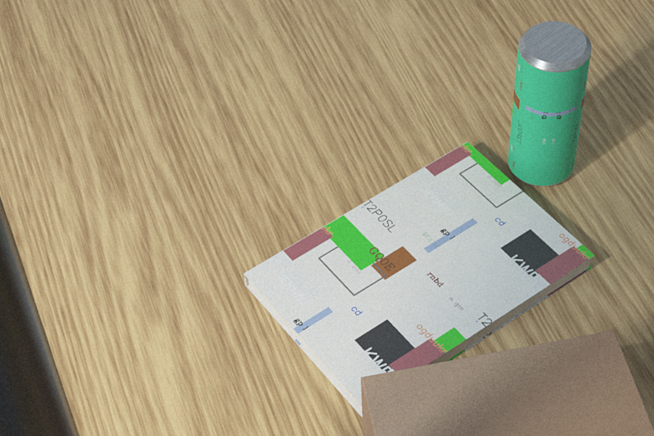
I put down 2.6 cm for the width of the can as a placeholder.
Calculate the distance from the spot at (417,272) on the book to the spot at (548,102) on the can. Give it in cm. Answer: 15.8
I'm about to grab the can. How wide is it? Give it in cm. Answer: 5.2
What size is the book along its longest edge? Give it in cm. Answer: 21.8
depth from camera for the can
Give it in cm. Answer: 101.6
